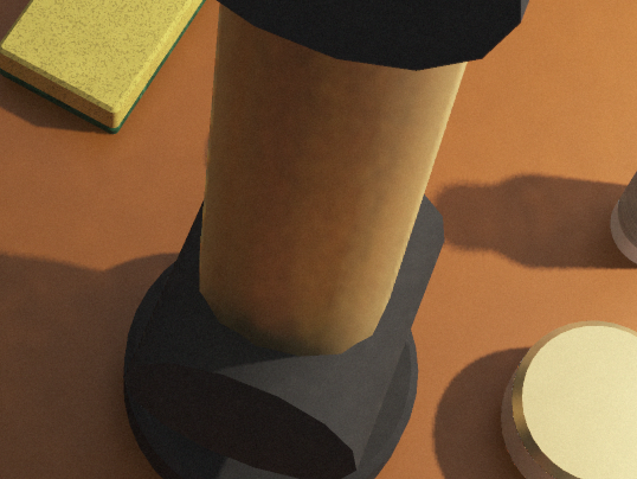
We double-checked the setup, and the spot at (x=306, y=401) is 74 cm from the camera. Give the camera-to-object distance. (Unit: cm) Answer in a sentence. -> The distance between the lens and the spot at (x=306, y=401) is 74 cm.
